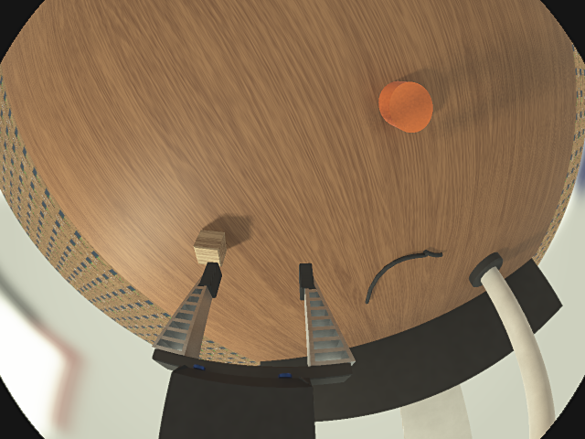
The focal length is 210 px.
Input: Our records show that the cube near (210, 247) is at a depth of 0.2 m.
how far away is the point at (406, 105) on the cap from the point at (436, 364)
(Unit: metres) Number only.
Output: 0.595
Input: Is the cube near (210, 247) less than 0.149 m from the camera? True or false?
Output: False
